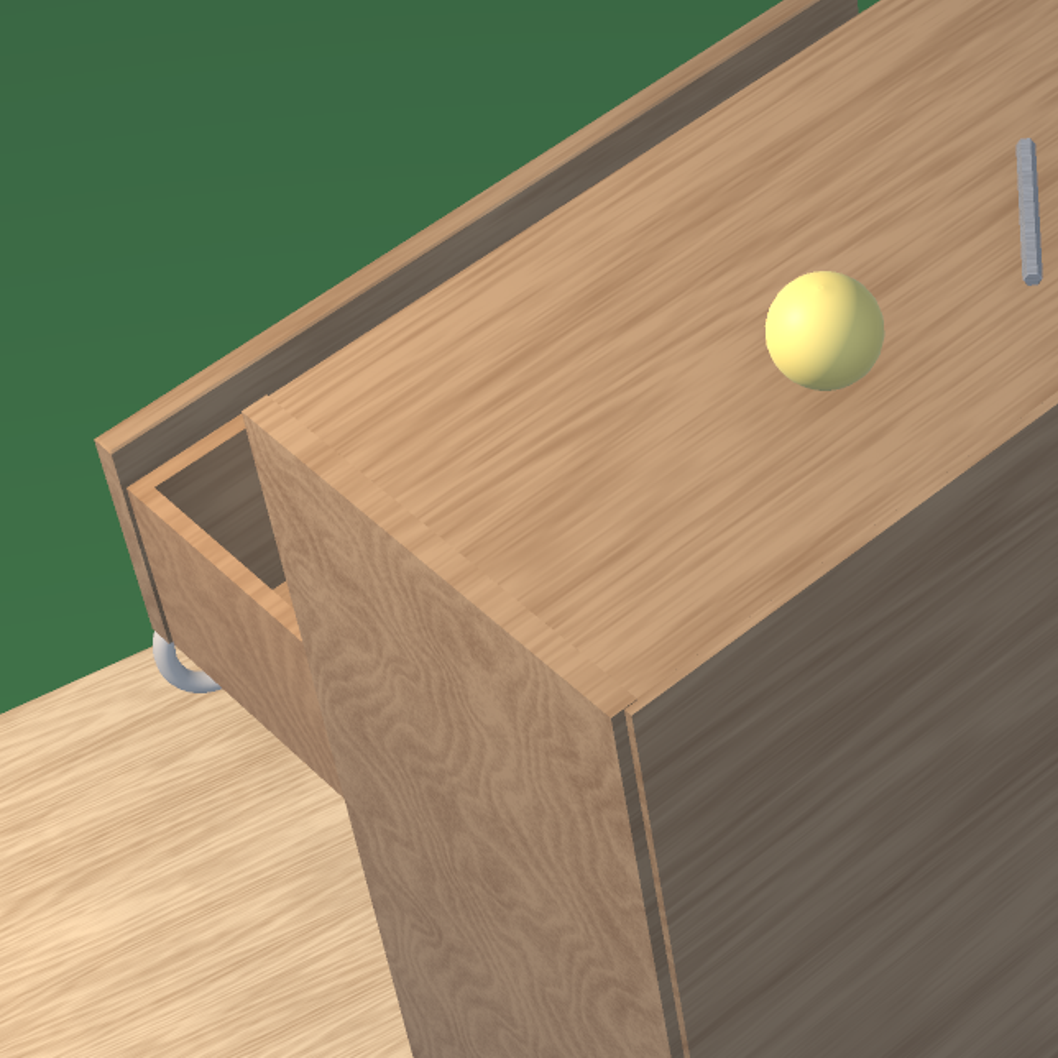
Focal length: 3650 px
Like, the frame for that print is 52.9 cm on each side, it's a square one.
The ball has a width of 3.9 cm.
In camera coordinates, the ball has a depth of 119.5 cm.
